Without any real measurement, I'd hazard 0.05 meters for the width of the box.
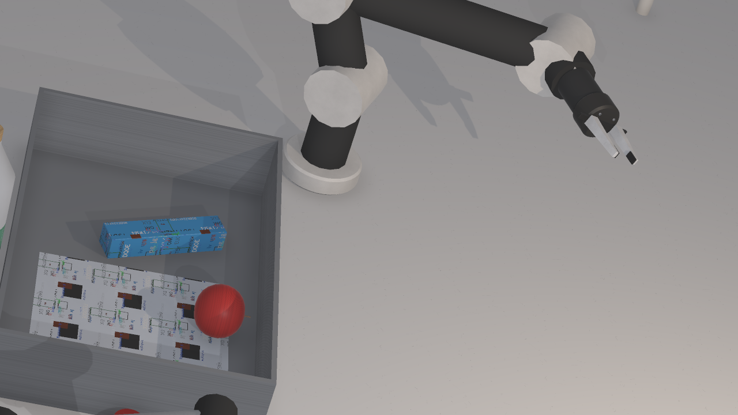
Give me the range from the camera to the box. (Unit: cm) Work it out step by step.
True span ≈ 5.5 cm
Edges: (162, 219), (164, 254)
Apparent span = sqrt((164 - 162)^2 + (254 - 219)^2) = 35 px
Focal length ≈ 2090 px
Depth = focal length * true span / apparent span = 2090 * 5.5 / 35 = 328.4 cm
